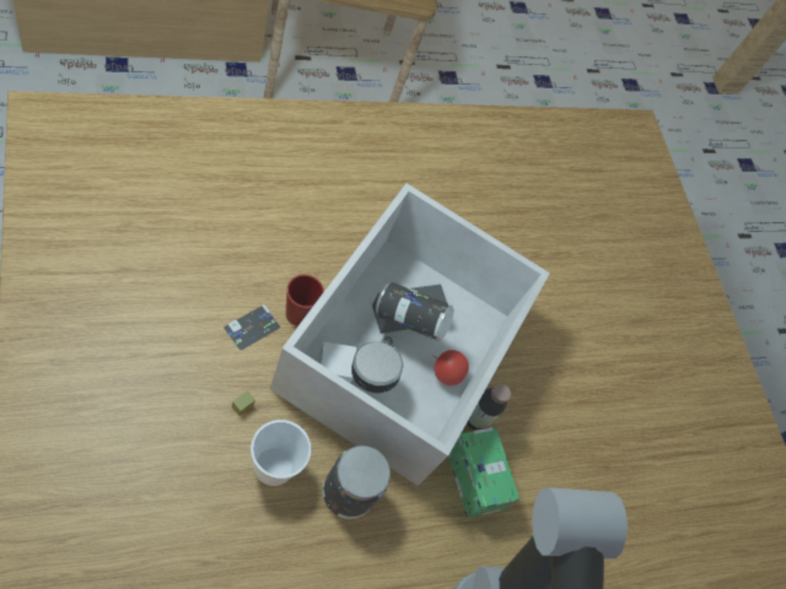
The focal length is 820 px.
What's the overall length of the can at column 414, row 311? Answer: It's 0.4 ft long.
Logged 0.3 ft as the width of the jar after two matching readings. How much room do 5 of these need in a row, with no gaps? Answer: That would be 1.5 ft.
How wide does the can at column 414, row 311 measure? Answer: 0.2 ft
